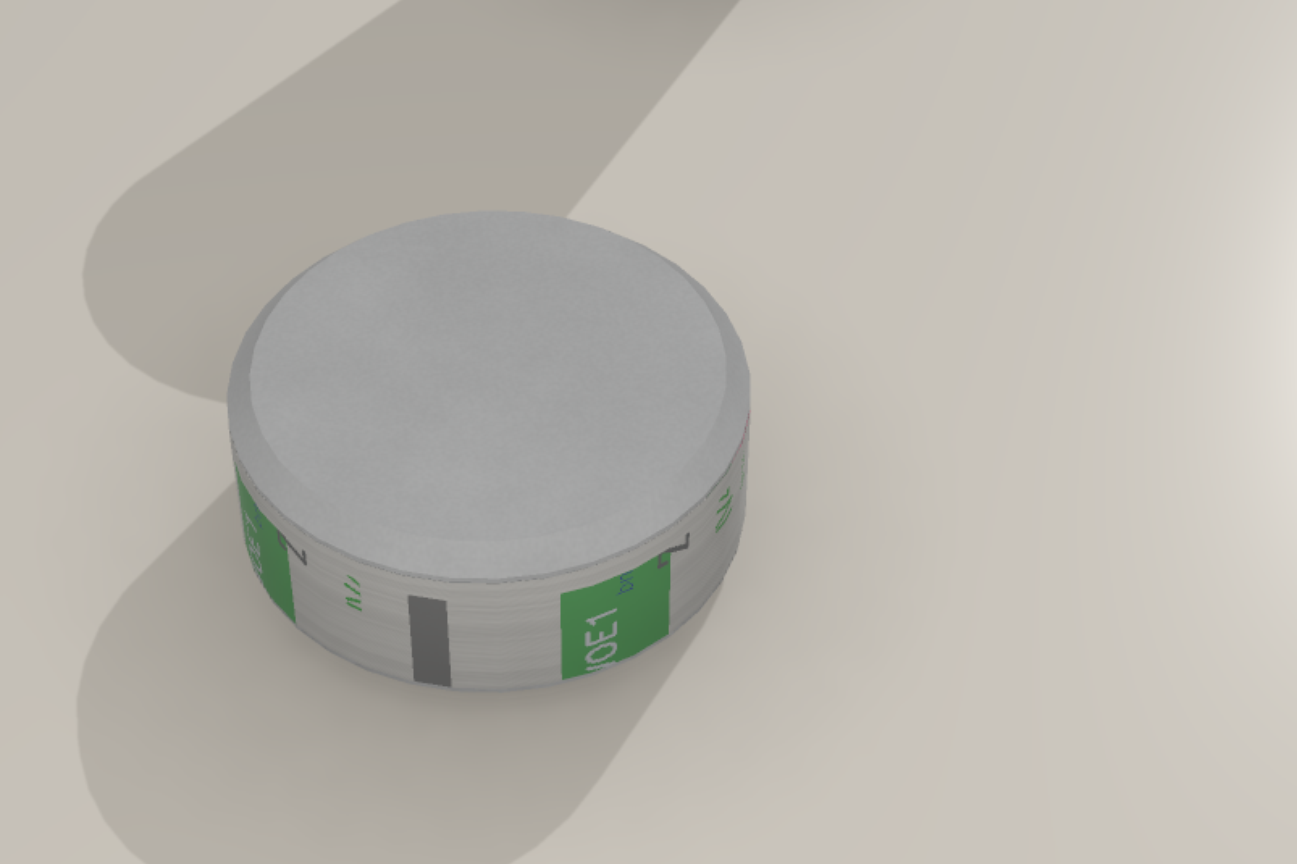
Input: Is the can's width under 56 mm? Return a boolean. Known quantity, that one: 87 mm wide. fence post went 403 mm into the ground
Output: false
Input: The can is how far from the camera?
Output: 470 mm from the camera.
